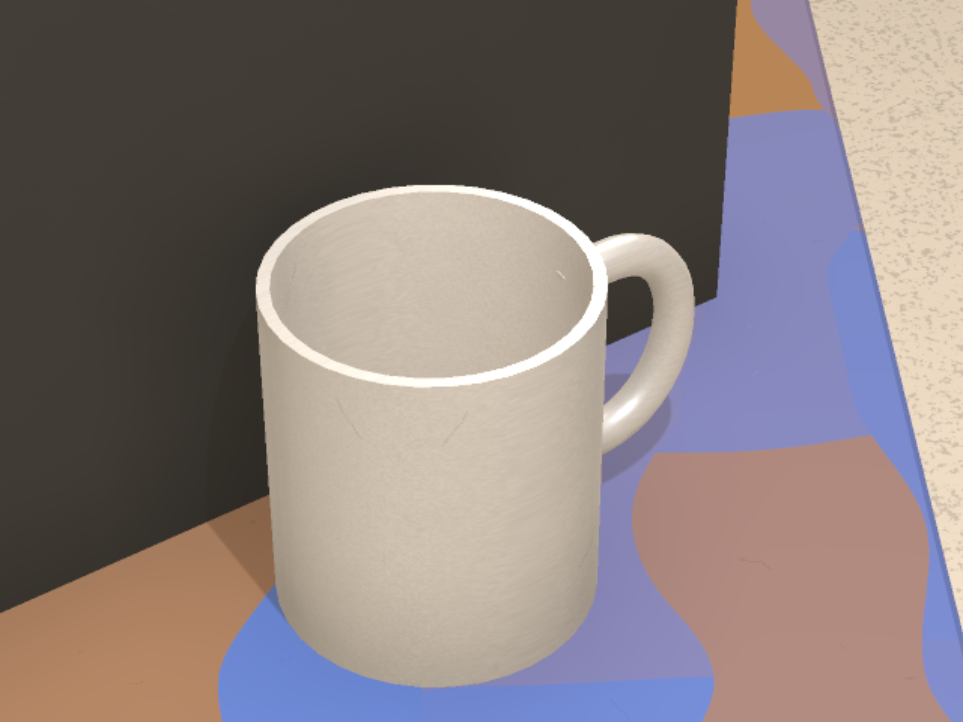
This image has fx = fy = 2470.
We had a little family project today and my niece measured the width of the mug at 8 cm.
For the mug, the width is 8 cm.
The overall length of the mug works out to 12 cm.
